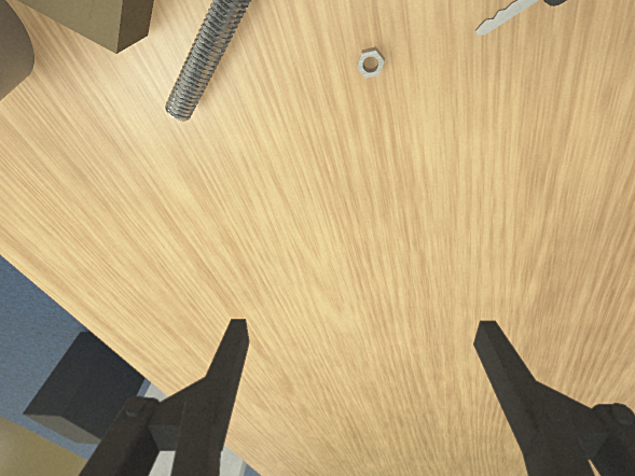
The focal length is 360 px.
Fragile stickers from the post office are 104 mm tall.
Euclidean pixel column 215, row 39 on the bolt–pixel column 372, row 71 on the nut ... 83 mm.
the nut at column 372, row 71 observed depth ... 195 mm.
